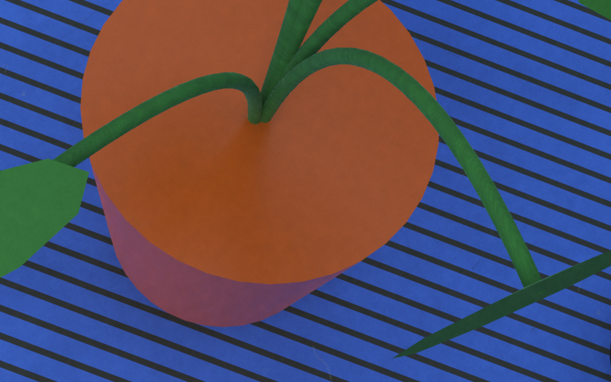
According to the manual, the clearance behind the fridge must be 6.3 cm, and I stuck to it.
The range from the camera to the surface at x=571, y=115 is 65 cm.
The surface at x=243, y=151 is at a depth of 53 cm.
